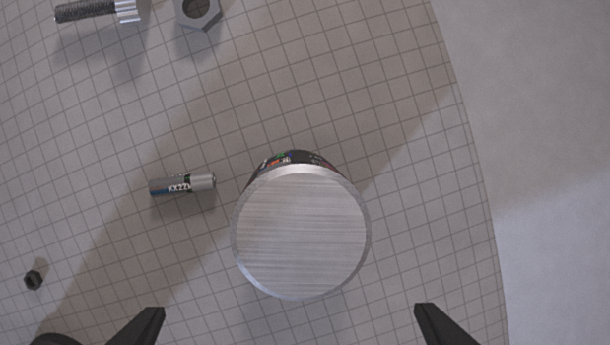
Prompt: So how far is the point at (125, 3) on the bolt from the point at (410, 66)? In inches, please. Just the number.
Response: 8

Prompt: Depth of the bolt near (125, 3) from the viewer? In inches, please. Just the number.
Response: 10

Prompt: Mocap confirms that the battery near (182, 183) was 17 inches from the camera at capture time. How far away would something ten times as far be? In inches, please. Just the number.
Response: 170

